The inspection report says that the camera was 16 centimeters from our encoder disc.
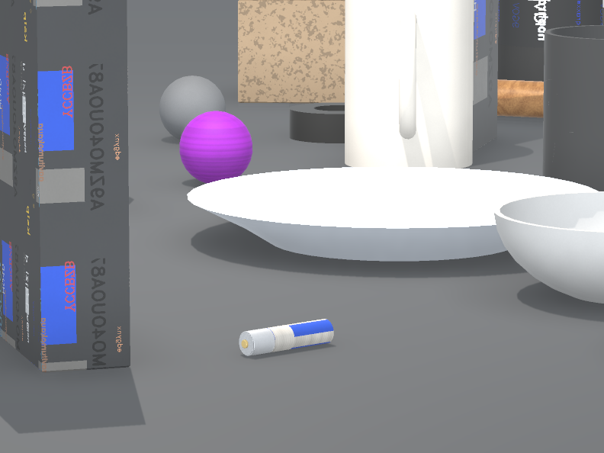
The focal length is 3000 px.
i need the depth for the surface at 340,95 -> about 215 centimeters
